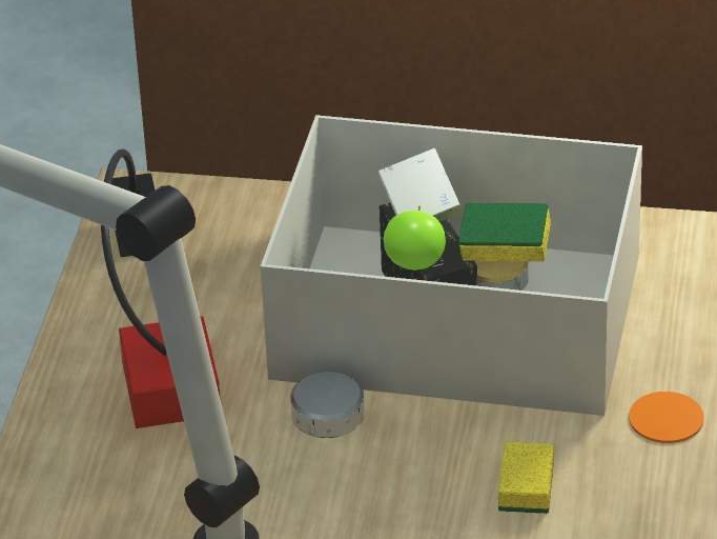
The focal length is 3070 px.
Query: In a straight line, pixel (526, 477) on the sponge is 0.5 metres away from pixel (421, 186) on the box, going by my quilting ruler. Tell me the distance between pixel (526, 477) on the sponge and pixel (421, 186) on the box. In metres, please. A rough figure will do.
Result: 0.5
